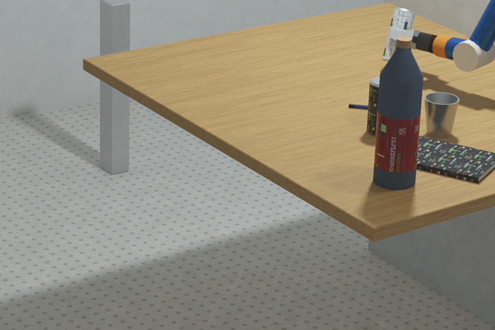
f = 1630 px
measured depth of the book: 3.44 m.
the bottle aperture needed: 0.09 m.
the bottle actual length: 0.32 m.
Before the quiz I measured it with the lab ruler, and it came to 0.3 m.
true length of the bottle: 0.3 m.
